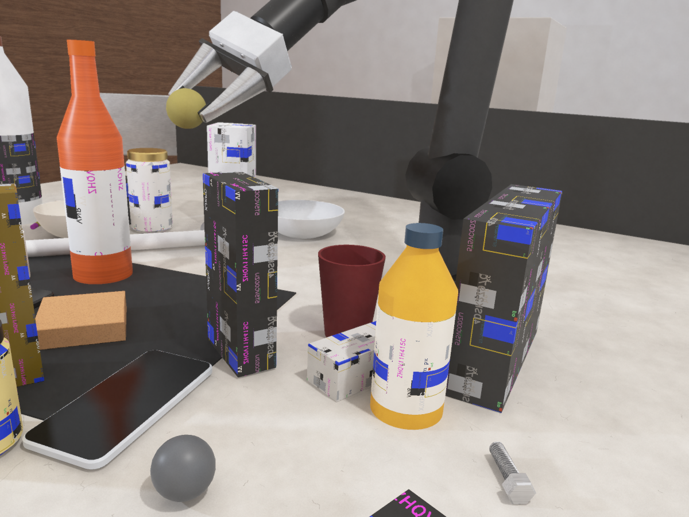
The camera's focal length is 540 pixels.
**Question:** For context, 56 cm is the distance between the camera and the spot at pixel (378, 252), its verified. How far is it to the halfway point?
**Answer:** 28 cm.

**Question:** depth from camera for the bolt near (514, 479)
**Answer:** 35.1 cm.

